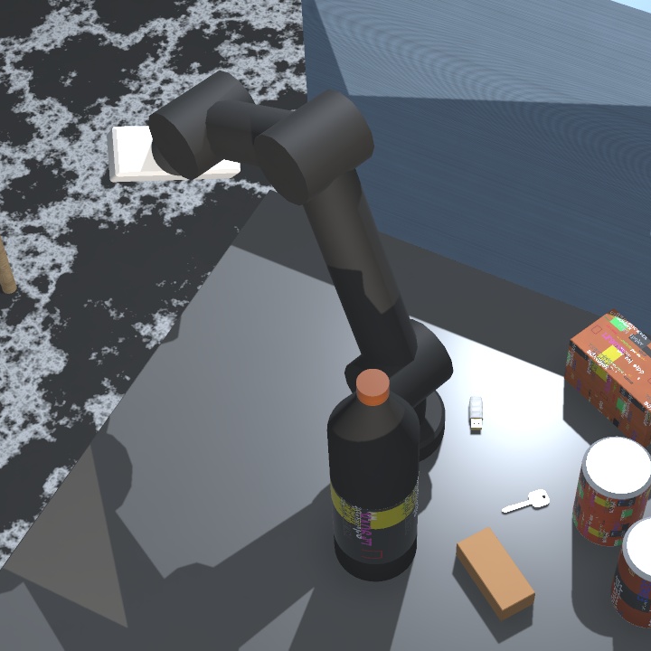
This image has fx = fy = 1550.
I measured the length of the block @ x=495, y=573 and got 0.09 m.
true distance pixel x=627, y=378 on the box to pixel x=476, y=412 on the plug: 0.17 m
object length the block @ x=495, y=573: 0.09 m
